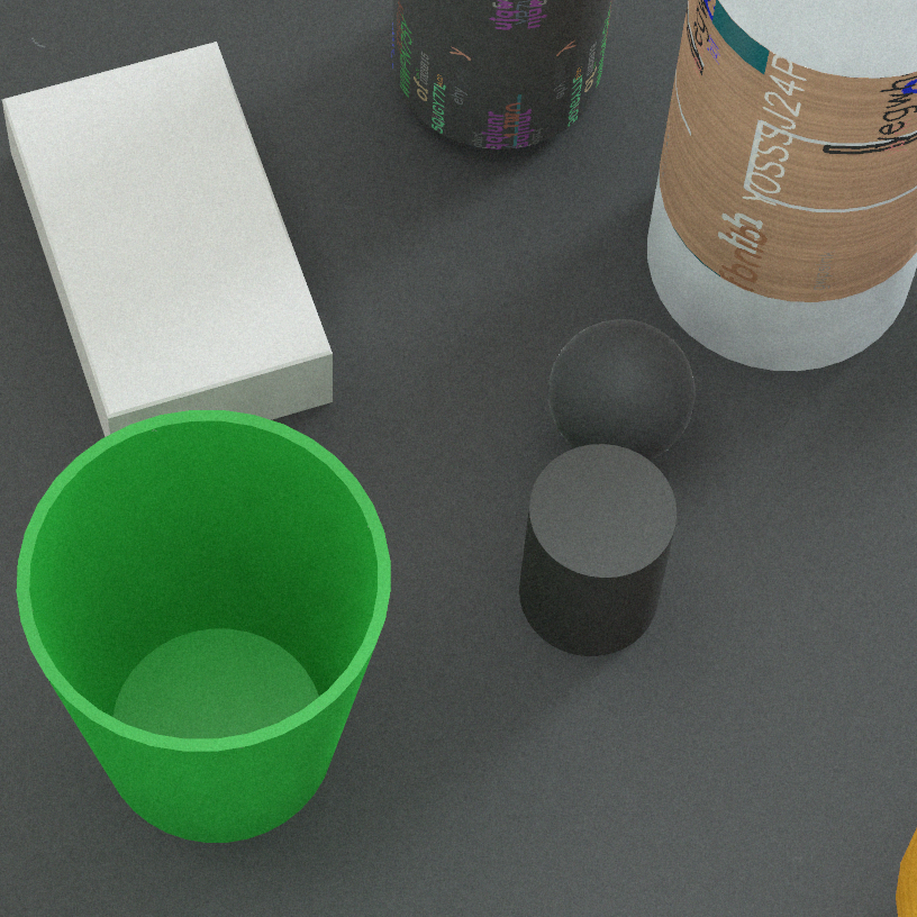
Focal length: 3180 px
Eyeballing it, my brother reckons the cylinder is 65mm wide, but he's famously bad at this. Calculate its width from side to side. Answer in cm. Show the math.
Depth ≈ 80.9 cm
Endpoints: (524, 541), (666, 559)
Size in pixels = √((666 - 524)² + (559 - 541)²) = 143 px
Physical size = depth · size in pixels / focal length = 80.9 · 143 / 3180 = 3.6 cm
